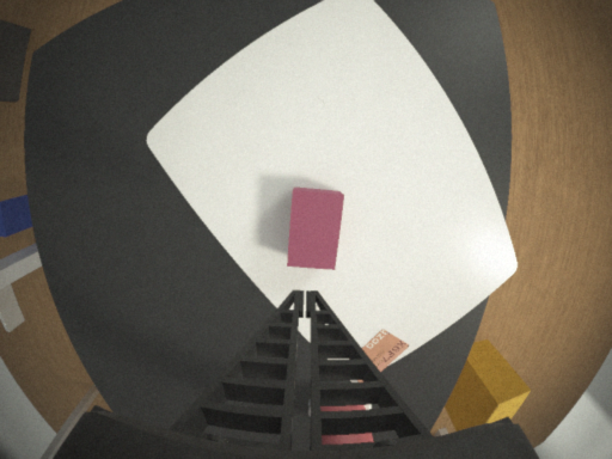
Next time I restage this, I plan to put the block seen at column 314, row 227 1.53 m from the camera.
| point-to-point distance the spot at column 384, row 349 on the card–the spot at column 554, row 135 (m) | 1.53 |
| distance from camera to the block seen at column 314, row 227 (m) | 0.22 |
